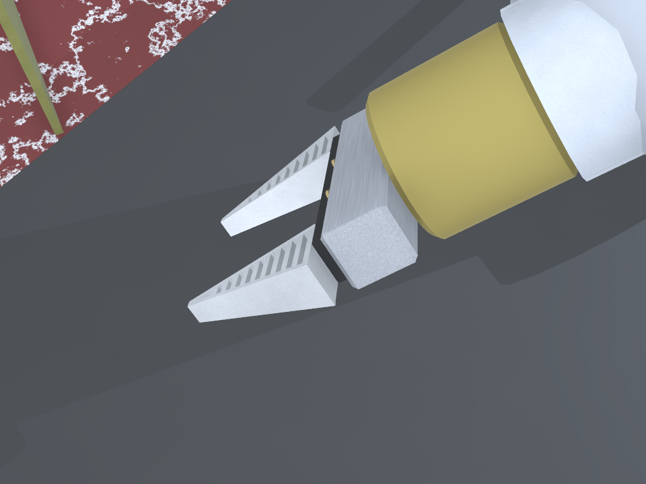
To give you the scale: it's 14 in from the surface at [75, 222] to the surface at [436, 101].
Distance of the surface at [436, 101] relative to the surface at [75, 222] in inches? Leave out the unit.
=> 14
